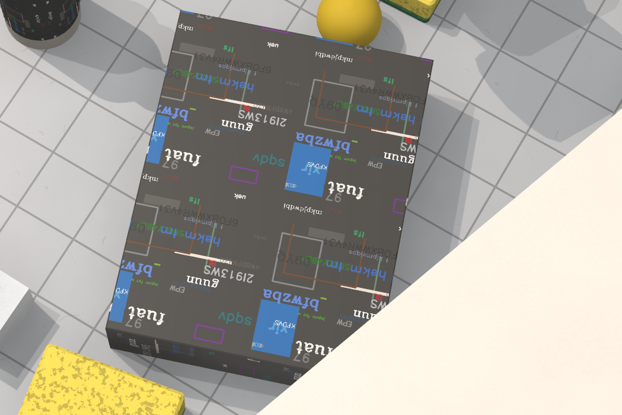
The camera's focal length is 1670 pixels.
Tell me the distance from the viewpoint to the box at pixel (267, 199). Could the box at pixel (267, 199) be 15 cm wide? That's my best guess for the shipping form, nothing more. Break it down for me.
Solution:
Actual span ≈ 16.3 cm
Opposite edges: (141, 177), (401, 230)
Span in pixels = √((401 − 141)² + (230 − 177)²) = 265 px
Depth = focal length × actual span / span in pixels = 1670 × 16.3 / 265 = 102.7 cm
